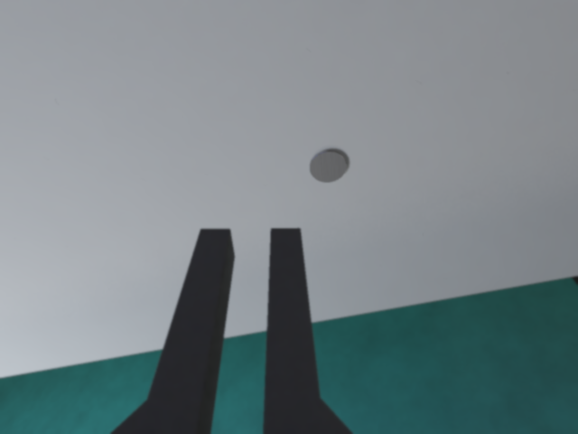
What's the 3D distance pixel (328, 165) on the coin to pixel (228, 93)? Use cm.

6.8 cm

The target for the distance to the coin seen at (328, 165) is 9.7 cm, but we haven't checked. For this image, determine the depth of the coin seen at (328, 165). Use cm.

19.6 cm

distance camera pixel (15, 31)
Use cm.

15.4 cm

